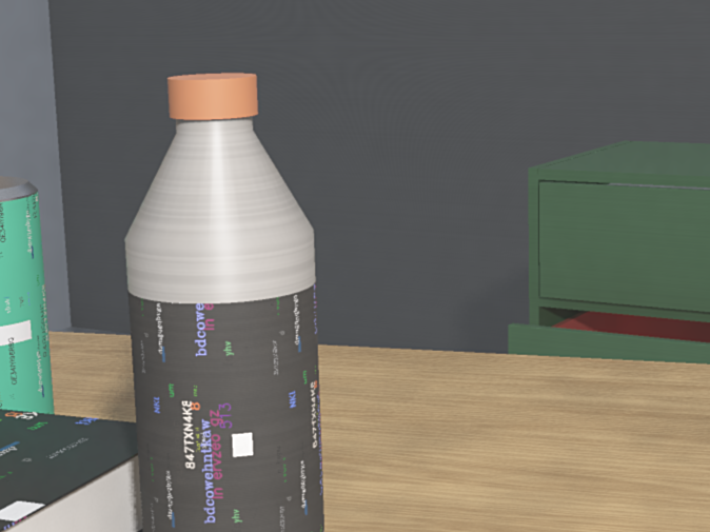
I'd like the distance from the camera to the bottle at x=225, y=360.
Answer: 51.8 cm.
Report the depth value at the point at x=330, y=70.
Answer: 434.4 cm.
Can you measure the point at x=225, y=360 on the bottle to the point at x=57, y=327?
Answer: 455 cm.
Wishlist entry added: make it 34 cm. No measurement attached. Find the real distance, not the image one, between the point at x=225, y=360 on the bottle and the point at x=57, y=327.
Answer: 455 cm.
